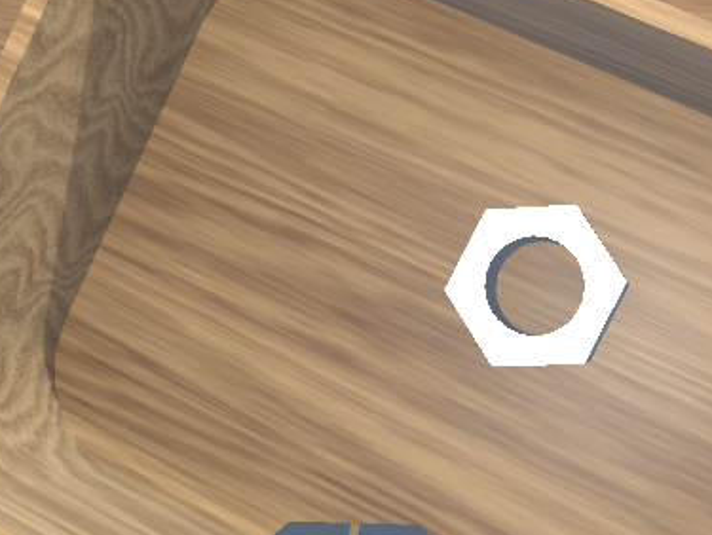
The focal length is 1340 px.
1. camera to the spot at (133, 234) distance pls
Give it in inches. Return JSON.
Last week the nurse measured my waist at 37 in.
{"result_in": 14.7}
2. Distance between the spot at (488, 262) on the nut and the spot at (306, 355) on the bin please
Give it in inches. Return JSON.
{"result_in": 2.4}
